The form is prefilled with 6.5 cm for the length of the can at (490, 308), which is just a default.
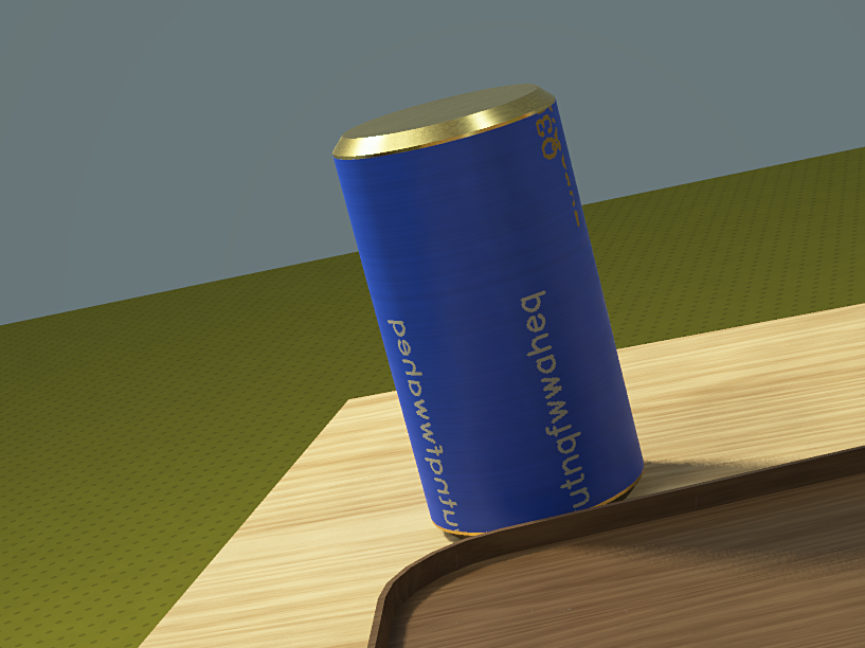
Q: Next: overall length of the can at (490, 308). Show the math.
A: Depth ≈ 55.5 cm
Edge pixels: (437, 99), (539, 519)
Span in the image = √((539 - 437)² + (519 - 99)²) = 432 px
Focal length ≈ 1920 px
Real span = depth × span in the image / focal length = 55.5 × 432 / 1920 = 12.5 cm
